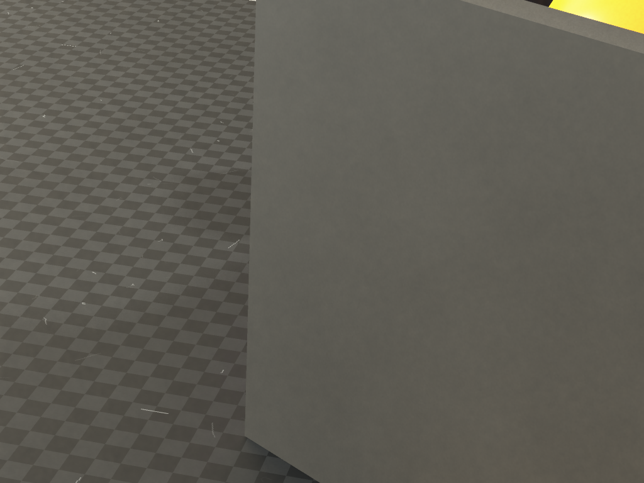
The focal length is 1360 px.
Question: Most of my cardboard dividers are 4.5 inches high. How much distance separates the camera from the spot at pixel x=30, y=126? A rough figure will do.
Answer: approx. 28 inches

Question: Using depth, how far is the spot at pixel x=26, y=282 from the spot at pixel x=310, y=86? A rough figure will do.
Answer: approx. 8 inches

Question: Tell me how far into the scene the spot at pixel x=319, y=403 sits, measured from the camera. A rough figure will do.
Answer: approx. 17 inches

